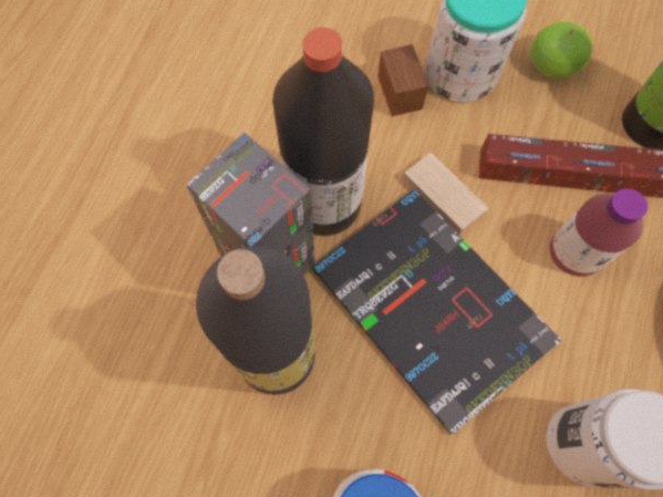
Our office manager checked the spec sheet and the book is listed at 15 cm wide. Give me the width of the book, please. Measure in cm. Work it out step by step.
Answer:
Actual span: about 15.0 cm (your figure)
Answer: 15.0 cm
